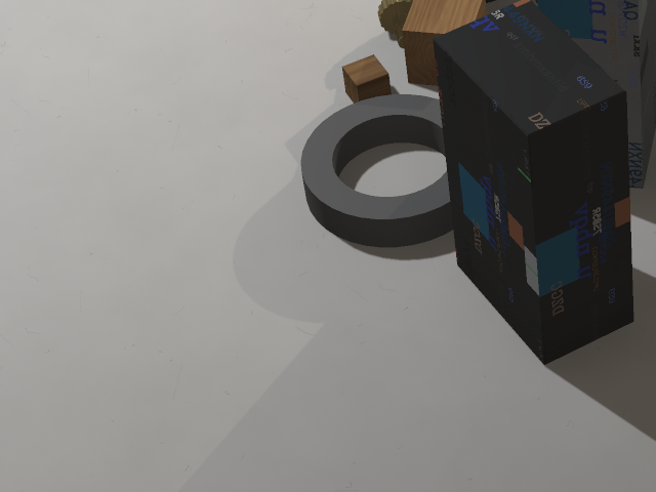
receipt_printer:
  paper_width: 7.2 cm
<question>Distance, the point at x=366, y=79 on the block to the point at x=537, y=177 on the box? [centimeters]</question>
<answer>around 28.7 cm</answer>
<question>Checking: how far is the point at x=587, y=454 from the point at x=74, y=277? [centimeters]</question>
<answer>around 34.8 cm</answer>
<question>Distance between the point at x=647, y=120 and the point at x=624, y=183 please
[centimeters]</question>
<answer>around 15.6 cm</answer>
